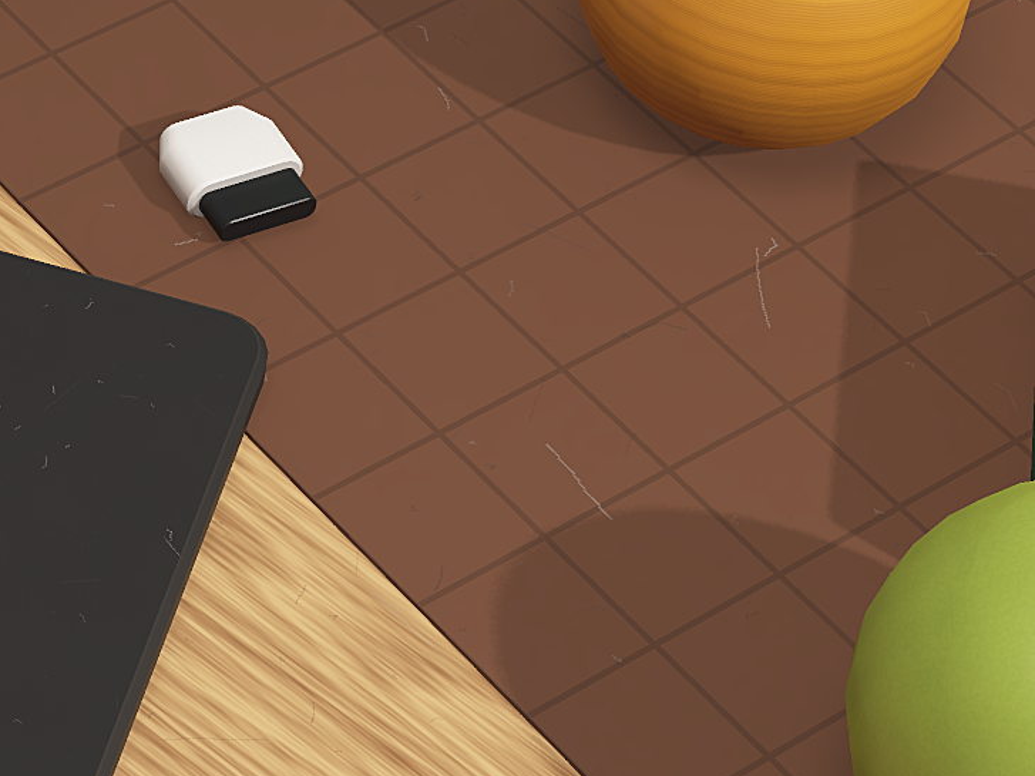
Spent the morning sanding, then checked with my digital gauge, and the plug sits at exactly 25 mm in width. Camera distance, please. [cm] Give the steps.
Actual size ≈ 2.5 cm (as stated)
Opposite edges: (174, 190), (296, 153)
Apparent size = sqrt((296 - 174)^2 + (190 - 153)^2) = 127 px
Focal length ≈ 4610 px
Distance = focal length * actual size / apparent size = 4610 * 2.5 / 127 = 90.7 cm
